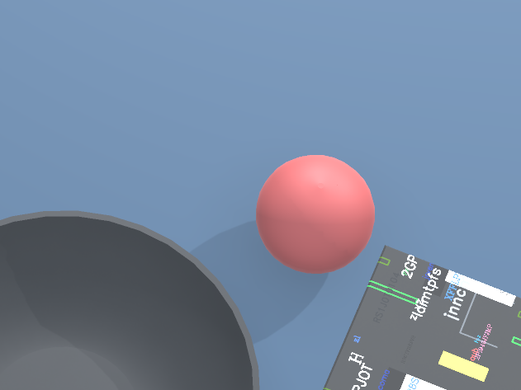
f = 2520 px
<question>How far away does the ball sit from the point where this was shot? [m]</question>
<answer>1.171 metres.</answer>
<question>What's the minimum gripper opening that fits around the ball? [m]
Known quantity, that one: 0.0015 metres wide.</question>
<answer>That 0.0015 metres doesn't fit this picture. I'd estimate 0.056 metres.</answer>
